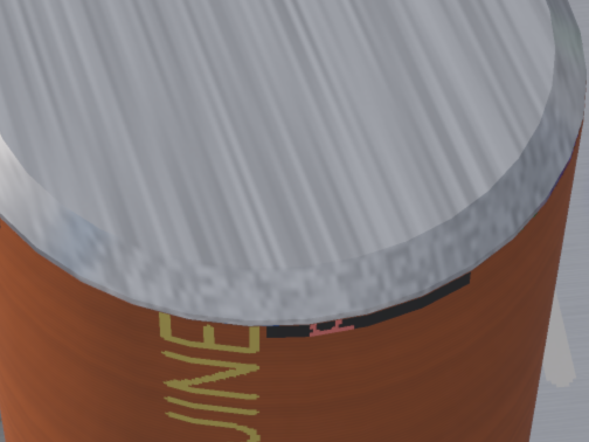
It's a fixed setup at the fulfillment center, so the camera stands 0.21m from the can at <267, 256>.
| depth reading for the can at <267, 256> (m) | 0.21 |
